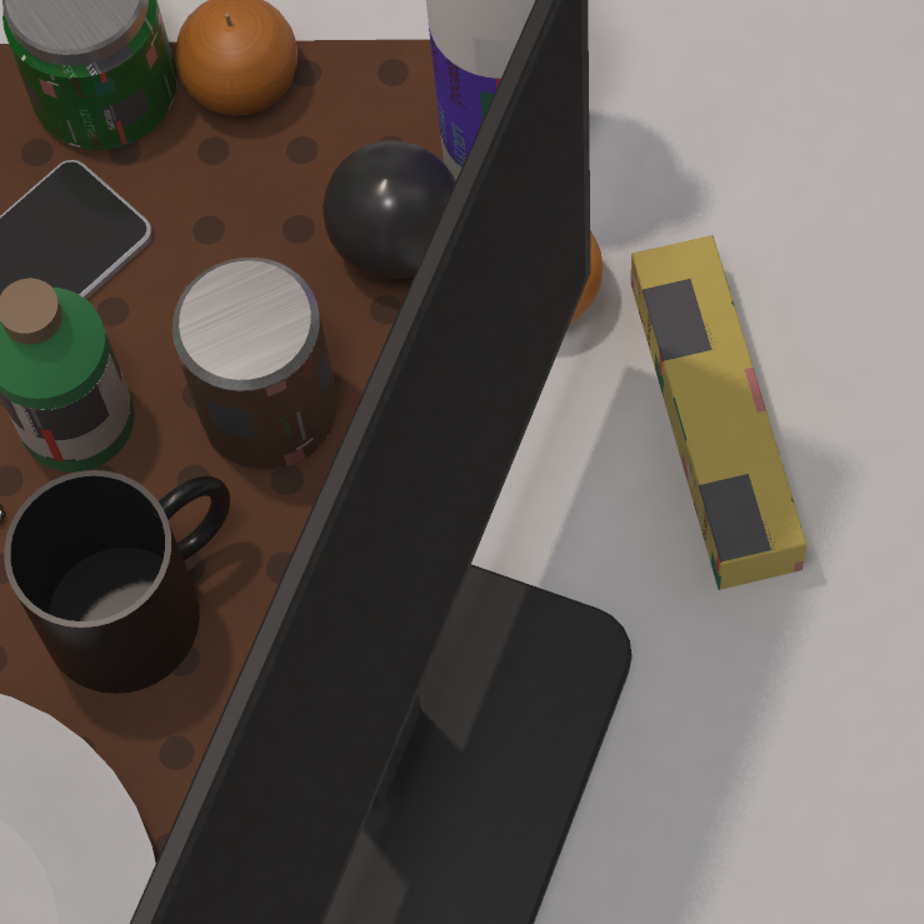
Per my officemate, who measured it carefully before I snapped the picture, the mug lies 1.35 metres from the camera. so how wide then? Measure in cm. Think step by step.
Distance ≈ 135.0 cm (as stated)
Opposite edges: (7, 576), (192, 586)
Size in pixels = sqrt((192 - 7)^2 + (586 - 576)^2) = 185 px
Focal length ≈ 2730 px
True size = distance * size in pixels / focal length = 135.0 * 185 / 2730 = 9.1 cm
